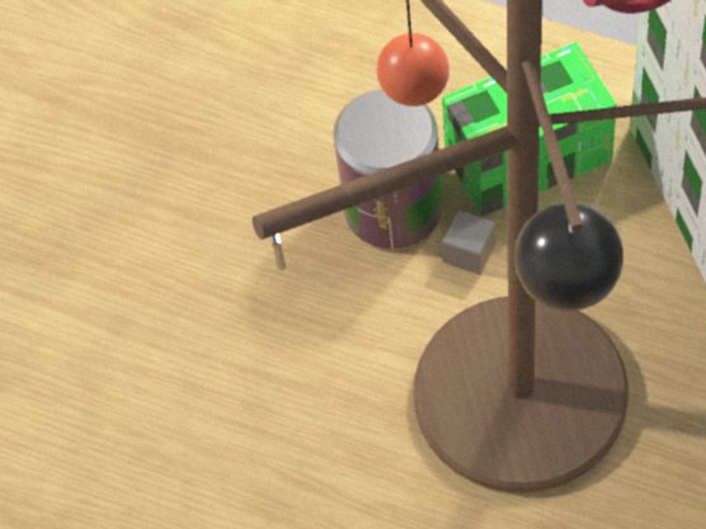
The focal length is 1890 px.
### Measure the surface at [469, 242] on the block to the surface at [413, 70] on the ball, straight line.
0.315 metres

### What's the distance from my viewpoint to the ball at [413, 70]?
1.08 metres

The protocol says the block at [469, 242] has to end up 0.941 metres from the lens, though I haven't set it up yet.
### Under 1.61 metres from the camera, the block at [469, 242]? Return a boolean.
true

